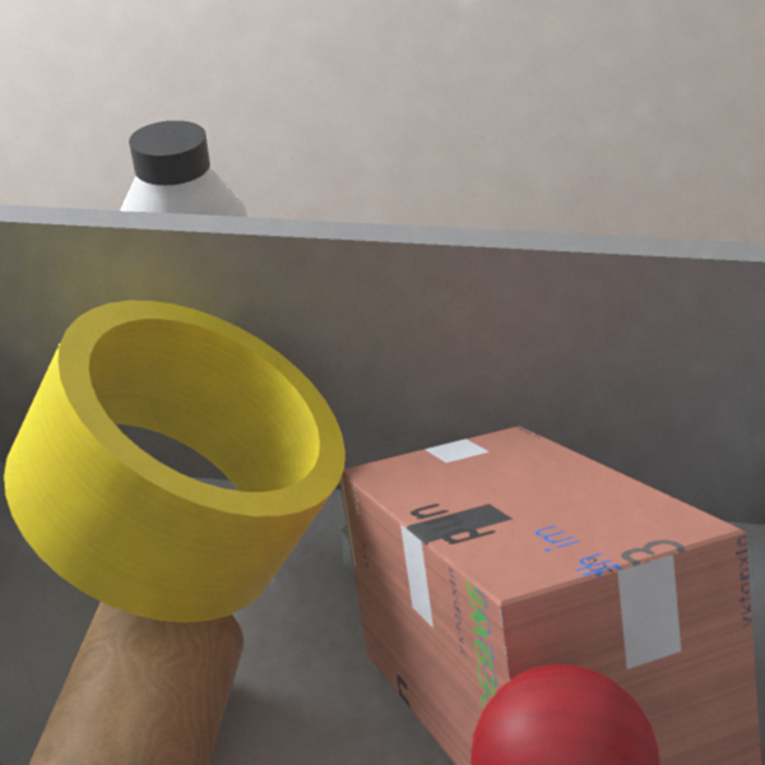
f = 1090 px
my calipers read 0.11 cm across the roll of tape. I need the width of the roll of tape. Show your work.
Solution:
0.11 cm can't be right, so I'll go by the picture.
Depth ~ 32.3 cm
Edge pixels: (35, 397), (303, 531)
Span in the image = sqrt((303 - 35)**2 + (531 - 397)**2) = 300 px
True span = depth * span in the image / focal length = 32.3 * 300 / 1090 = 8.9 cm
